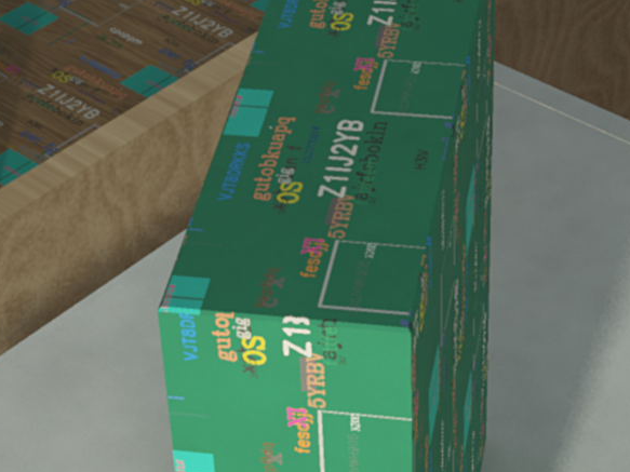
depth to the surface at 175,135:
1077 mm
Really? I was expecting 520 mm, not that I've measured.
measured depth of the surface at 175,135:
1077 mm
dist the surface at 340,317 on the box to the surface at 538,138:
393 mm
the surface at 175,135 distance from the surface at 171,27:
2029 mm
